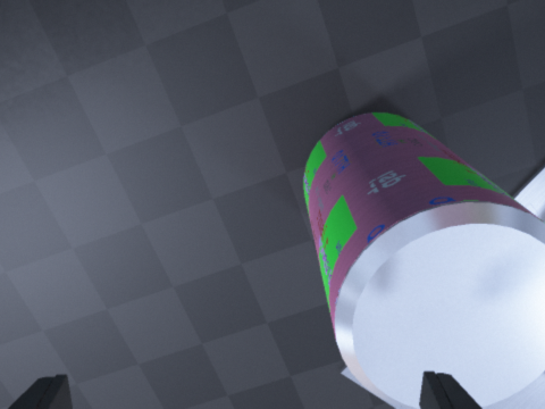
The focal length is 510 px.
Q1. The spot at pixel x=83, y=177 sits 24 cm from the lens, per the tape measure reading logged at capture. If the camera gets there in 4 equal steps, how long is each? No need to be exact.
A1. That would be 6 cm.

